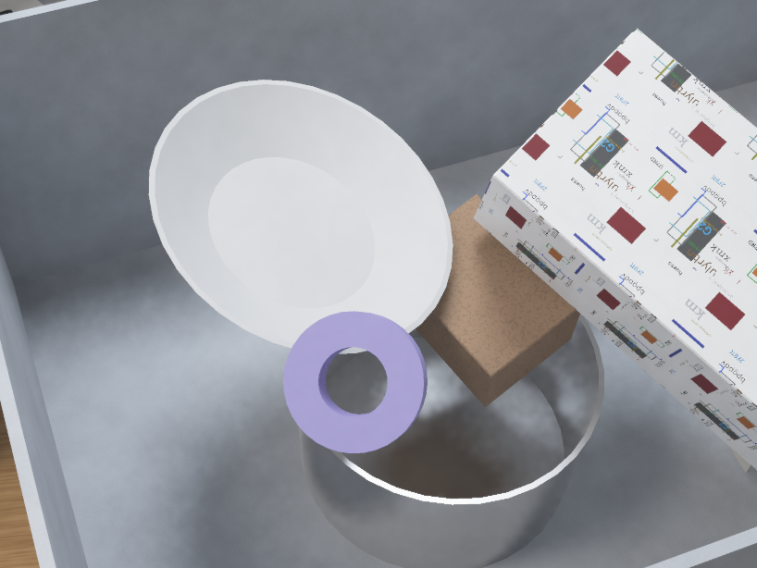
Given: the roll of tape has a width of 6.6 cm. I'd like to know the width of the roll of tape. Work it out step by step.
Real size = 6.6 cm (your figure)
So the width is 6.6 cm.
